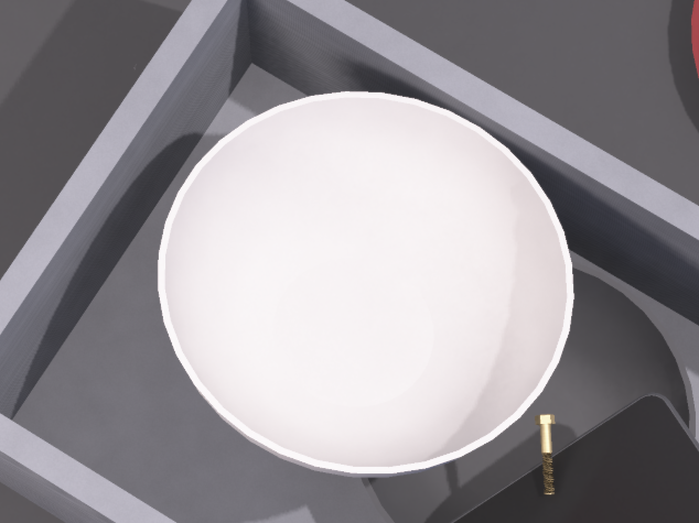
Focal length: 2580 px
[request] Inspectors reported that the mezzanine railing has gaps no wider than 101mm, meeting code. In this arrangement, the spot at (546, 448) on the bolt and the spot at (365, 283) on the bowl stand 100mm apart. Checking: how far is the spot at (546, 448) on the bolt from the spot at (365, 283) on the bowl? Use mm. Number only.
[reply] 100
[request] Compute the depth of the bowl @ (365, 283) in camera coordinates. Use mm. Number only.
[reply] 1008
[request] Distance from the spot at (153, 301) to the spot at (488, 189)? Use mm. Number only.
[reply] 152
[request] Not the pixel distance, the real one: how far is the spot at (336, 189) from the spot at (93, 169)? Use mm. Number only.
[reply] 101
